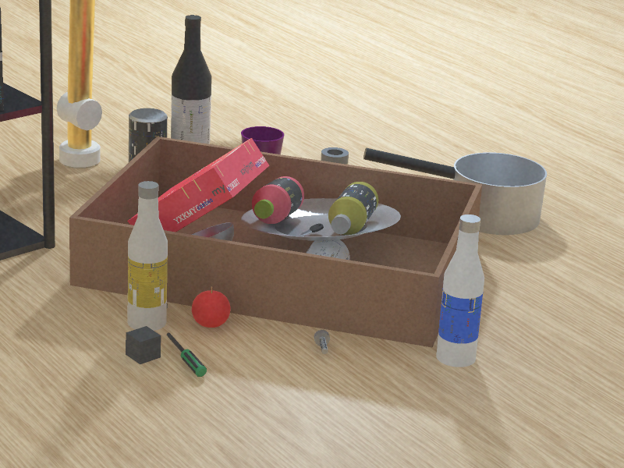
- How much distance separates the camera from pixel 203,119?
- 2.94 meters
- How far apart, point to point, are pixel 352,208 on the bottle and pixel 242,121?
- 0.8 meters
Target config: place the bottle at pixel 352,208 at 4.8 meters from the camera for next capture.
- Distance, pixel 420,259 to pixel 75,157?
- 0.73 meters
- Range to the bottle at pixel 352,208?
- 2.52 meters
